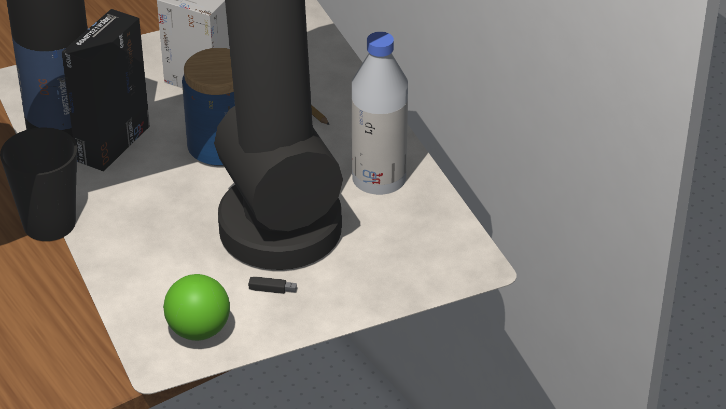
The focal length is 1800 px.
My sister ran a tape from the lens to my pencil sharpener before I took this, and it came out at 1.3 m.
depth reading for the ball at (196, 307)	1.9 m.
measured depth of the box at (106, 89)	2.1 m.
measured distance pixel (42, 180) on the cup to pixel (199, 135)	0.2 m.
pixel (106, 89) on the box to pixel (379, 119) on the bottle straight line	0.3 m.
